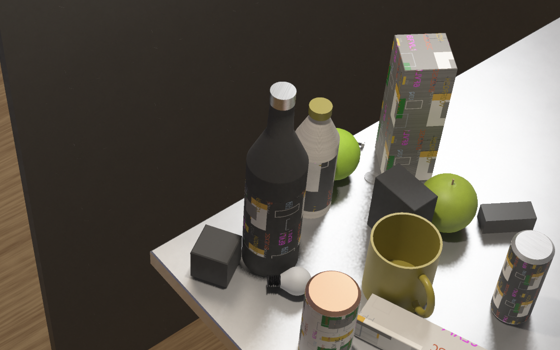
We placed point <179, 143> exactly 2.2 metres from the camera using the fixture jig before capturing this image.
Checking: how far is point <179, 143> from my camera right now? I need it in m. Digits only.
2.2

